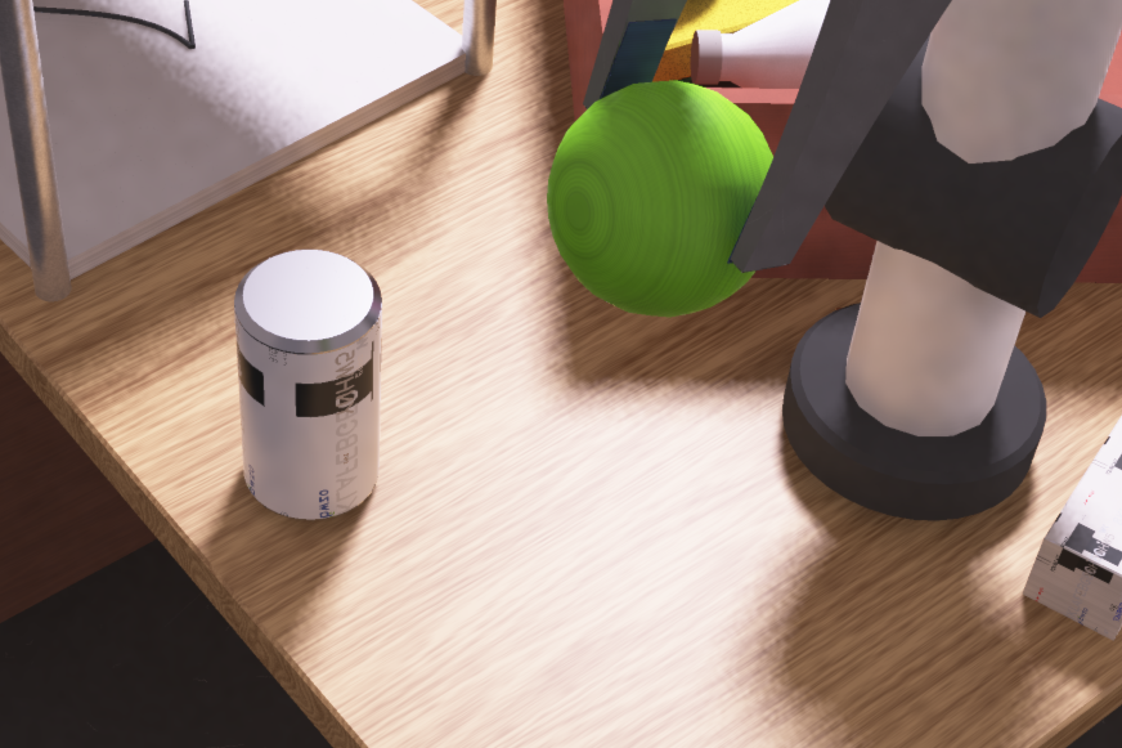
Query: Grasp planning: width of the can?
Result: 6.4 centimeters
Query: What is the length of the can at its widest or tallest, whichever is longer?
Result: 13.1 centimeters
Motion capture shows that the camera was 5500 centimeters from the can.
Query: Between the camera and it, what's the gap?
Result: I think there's been a mix-up: it looks like 88 centimeters, not 5500 centimeters.
